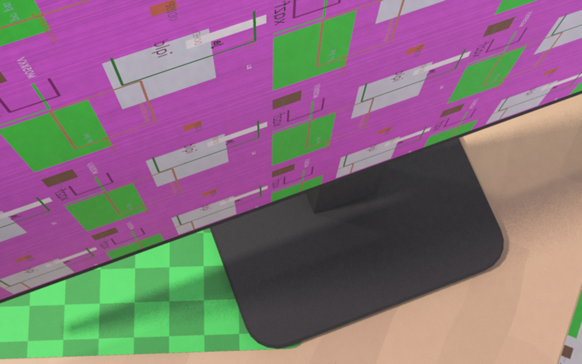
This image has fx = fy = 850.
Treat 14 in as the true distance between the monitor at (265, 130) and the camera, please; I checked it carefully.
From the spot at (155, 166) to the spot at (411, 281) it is 10 in.
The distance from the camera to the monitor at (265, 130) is 14 in.
